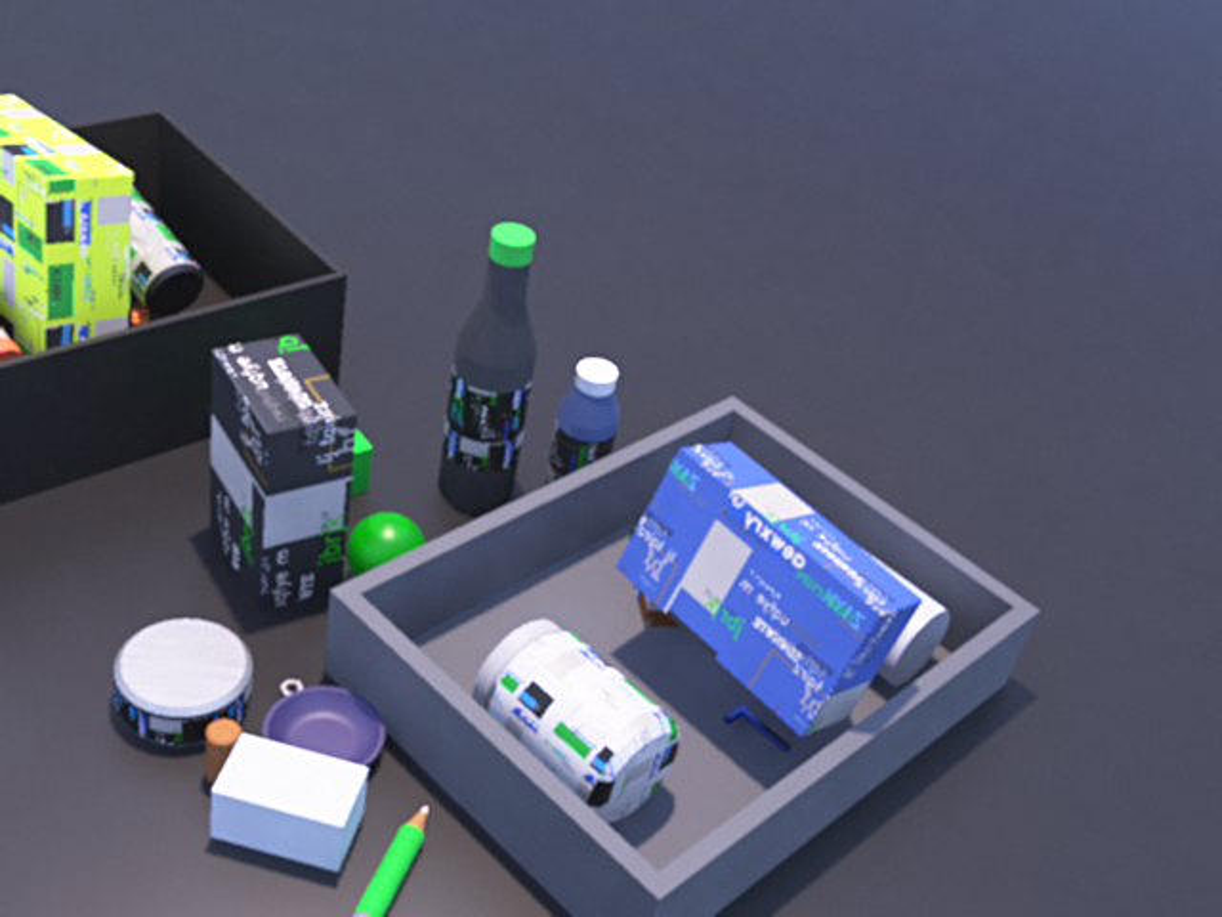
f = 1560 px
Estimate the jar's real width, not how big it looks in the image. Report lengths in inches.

2.9 inches

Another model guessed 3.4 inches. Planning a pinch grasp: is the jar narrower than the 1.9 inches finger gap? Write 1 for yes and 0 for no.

0

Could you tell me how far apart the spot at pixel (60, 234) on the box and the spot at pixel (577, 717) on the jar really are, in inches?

20.3 inches

